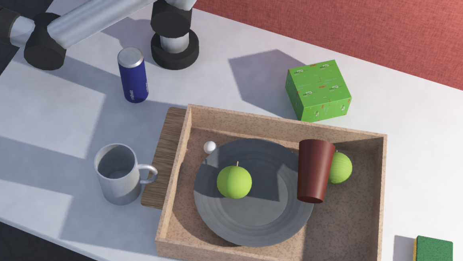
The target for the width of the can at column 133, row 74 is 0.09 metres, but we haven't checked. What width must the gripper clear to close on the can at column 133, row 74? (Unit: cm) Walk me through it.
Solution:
Distance from the camera: about 130.2 cm
Endpoints: (120, 77), (145, 72)
Apparent size = sqrt((145 - 120)^2 + (77 - 72)^2) = 25 px
Focal length: about 630 px
True size = distance from the camera * apparent size / focal length = 130.2 * 25 / 630 = 5.2 cm
